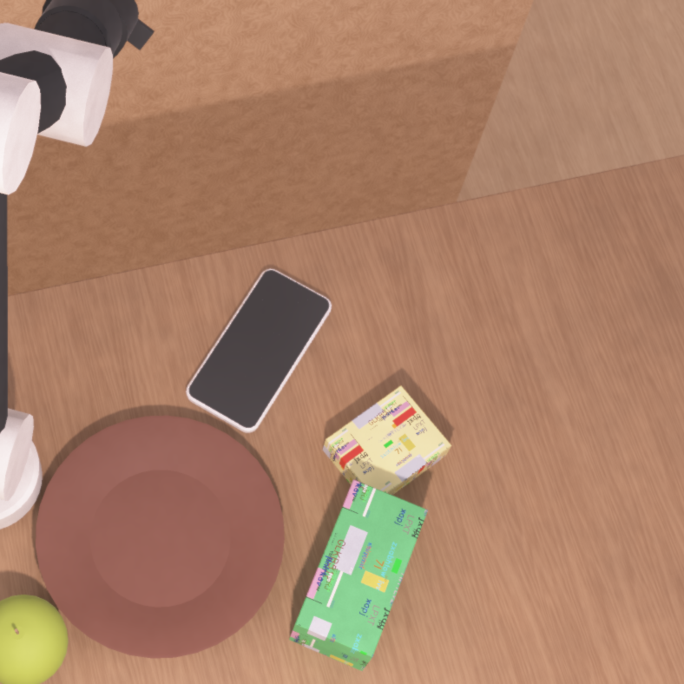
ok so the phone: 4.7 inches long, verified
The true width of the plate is 6.6 inches.
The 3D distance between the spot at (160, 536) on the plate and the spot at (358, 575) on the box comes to 5.6 inches.
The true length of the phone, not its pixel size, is 4.7 inches.
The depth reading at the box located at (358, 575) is 34.5 inches.
